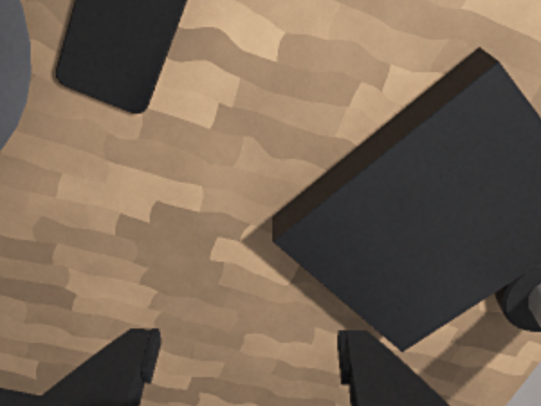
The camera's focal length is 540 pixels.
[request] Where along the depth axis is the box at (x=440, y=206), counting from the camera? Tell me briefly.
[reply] Looks like 16.3 in.
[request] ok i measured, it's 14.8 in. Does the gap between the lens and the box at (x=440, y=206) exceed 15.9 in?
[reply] No
